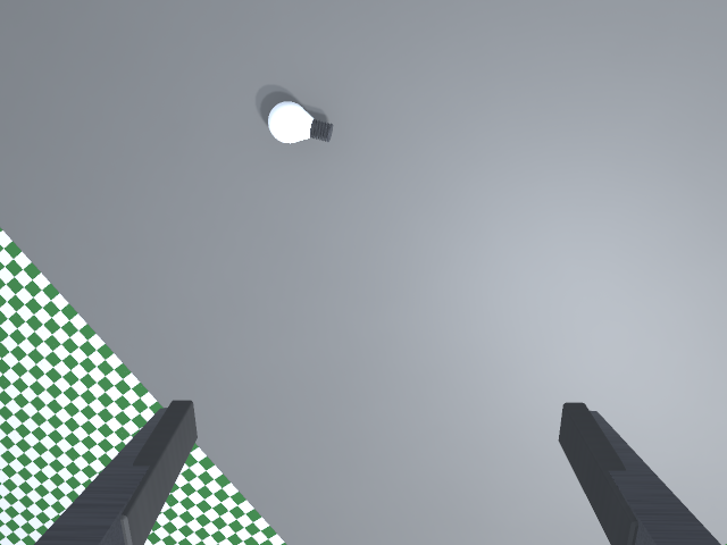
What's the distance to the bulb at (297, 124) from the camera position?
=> About 0.384m
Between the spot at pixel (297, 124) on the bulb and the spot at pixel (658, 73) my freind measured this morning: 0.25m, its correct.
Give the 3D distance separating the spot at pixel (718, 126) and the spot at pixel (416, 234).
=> About 0.222m
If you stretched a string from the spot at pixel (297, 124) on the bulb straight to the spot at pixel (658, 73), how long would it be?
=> 0.25m
